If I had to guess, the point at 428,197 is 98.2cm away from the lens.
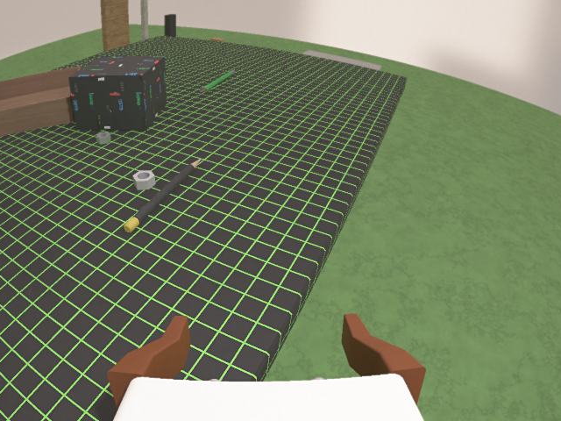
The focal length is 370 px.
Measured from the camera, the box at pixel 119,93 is 40.8cm away.
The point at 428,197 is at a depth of 169.1cm.
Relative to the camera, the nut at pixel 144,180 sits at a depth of 33.2cm.
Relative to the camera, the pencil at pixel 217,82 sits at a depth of 60.1cm.
